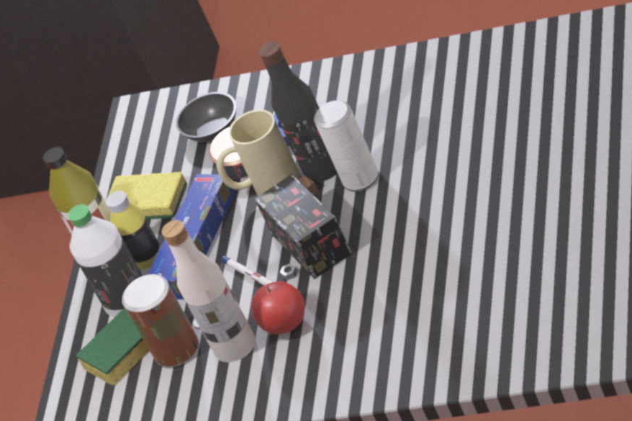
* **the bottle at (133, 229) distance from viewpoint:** 3.39 m
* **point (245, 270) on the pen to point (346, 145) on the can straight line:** 0.22 m
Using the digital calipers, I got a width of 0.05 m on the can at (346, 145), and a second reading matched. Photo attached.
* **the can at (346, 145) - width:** 0.05 m
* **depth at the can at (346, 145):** 3.24 m
